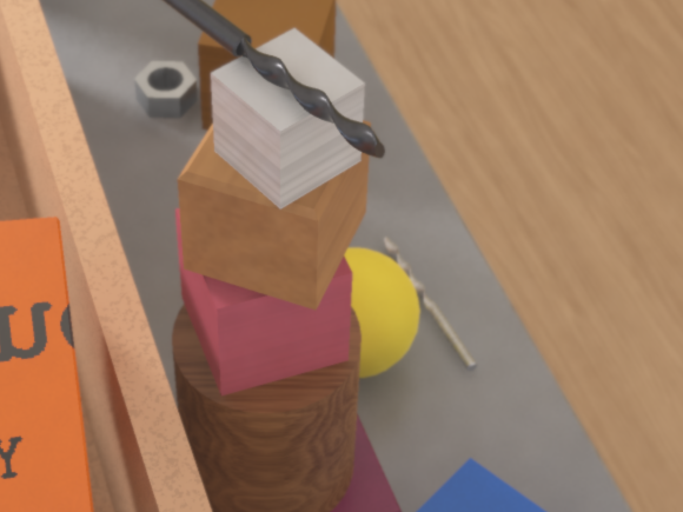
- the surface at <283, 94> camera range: 30.1 centimetres
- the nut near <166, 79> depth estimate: 56.8 centimetres
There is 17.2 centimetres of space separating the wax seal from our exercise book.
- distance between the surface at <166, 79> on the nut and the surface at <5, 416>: 27.7 centimetres
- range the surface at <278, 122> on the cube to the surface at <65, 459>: 8 centimetres
